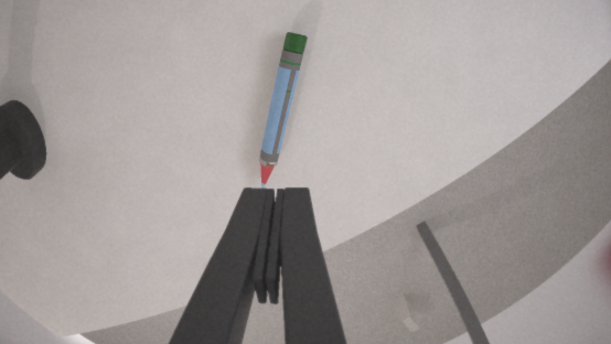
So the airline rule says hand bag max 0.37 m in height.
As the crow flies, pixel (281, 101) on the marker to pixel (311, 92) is 0.027 m.
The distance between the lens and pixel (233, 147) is 0.213 m.
